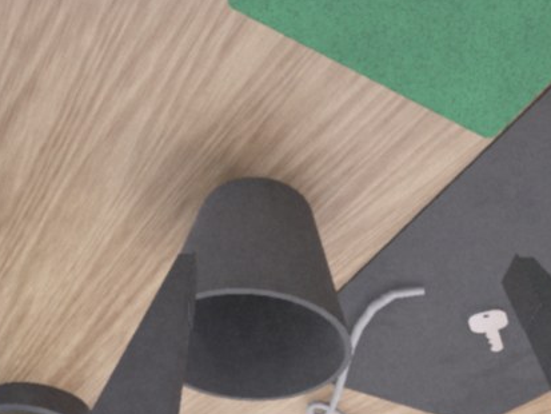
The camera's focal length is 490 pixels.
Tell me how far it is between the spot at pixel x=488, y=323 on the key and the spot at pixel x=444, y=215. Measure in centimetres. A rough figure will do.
around 11 cm
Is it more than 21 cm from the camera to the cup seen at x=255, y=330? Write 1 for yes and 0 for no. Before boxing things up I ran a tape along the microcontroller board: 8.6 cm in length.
1
